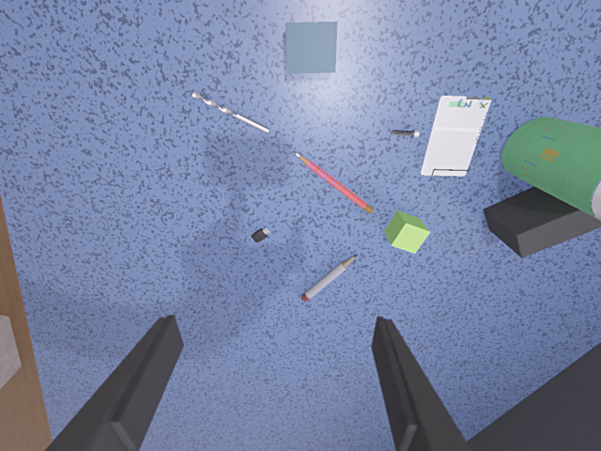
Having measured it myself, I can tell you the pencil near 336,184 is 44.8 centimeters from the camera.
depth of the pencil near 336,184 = 44.8 centimeters
